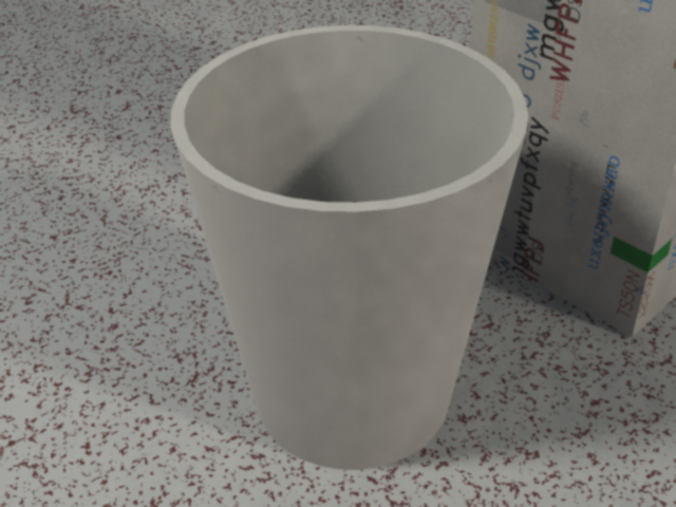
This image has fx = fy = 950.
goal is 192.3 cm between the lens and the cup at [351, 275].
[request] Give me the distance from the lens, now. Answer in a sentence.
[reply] The distance between the lens and the cup at [351, 275] is 20 cm.
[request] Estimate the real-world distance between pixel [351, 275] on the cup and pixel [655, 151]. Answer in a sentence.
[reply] In the real scene, pixel [351, 275] on the cup and pixel [655, 151] are separated by 10.4 cm, point to point.
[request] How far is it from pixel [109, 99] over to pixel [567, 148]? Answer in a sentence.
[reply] From pixel [109, 99] to pixel [567, 148] it is 21.6 cm.
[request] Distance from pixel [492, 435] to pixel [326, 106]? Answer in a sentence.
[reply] The distance from pixel [326, 106] to pixel [492, 435] is 10.2 cm.
